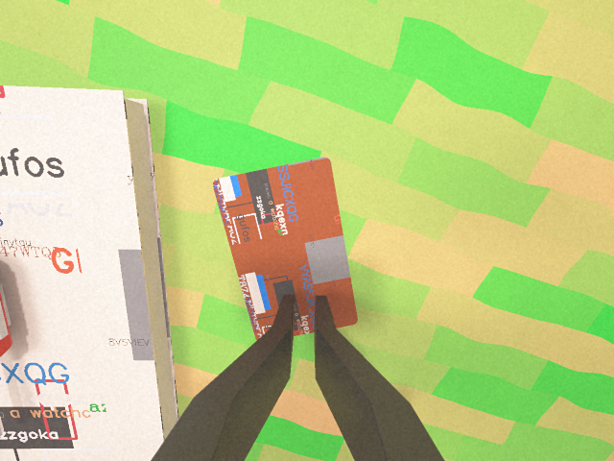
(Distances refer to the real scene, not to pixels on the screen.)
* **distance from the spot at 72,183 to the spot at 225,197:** 5.7 centimetres.
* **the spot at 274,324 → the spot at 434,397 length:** 11.7 centimetres.
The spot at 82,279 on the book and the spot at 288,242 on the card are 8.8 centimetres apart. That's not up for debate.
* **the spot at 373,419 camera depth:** 6.9 centimetres.
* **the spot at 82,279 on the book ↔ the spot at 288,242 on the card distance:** 8.8 centimetres.
